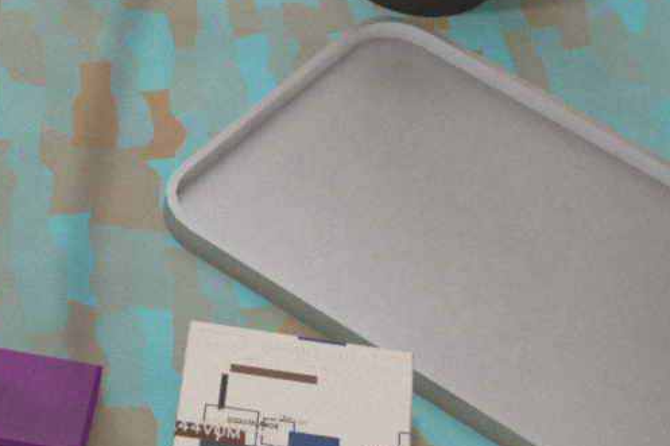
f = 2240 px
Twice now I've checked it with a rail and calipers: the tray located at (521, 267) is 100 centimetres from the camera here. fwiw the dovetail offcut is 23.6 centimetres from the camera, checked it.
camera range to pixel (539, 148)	105.9 centimetres.
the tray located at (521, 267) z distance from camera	100 centimetres.
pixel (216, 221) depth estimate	99.1 centimetres.
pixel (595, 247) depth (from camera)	101.7 centimetres.
